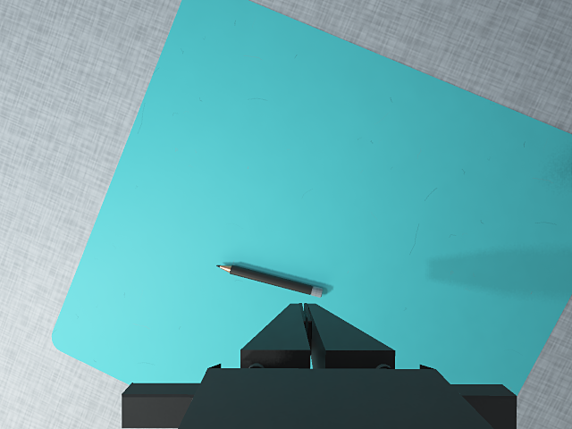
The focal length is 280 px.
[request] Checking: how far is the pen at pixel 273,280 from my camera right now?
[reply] 28.1 cm
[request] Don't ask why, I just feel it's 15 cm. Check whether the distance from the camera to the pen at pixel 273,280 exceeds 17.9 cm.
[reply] yep
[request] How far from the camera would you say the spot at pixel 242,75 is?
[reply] 28.2 cm
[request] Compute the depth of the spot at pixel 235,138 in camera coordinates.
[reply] 28.5 cm
